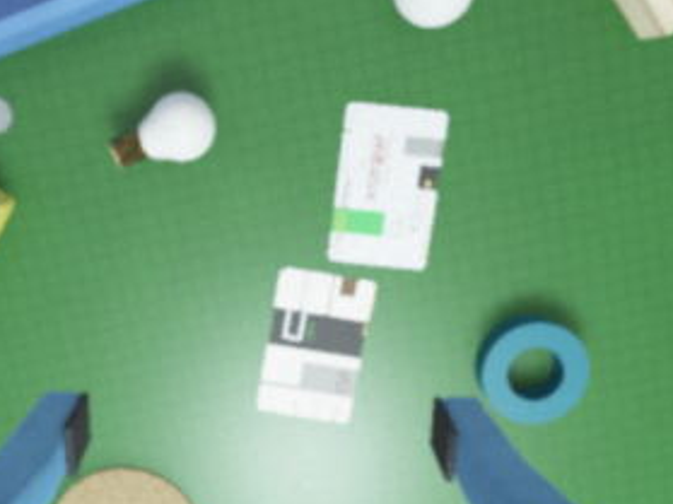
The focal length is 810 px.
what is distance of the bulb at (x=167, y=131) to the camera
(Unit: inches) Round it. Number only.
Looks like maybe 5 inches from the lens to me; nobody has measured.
16
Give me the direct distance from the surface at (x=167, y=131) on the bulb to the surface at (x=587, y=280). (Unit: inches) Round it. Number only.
10
